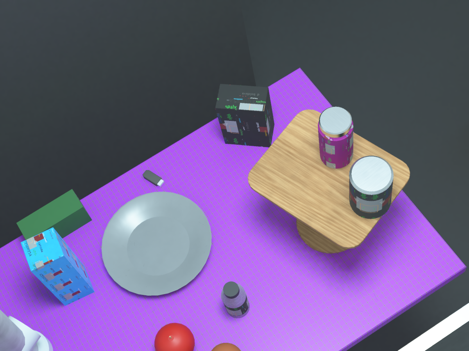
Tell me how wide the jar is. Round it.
6 cm.
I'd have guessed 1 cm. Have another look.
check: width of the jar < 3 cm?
No.
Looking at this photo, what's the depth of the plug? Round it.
182 cm.
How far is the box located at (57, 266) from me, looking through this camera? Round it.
157 cm.
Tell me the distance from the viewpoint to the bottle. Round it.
159 cm.
